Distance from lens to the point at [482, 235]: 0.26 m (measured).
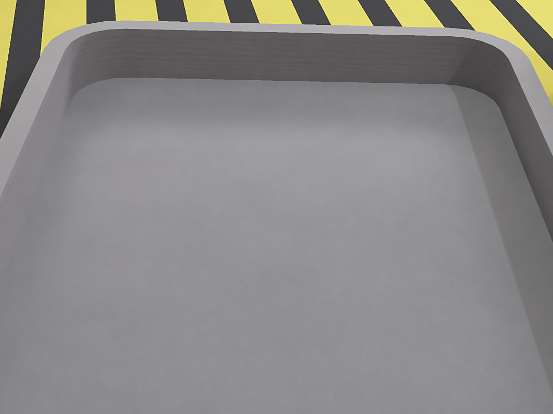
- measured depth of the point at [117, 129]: 0.304 m
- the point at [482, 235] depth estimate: 0.26 m
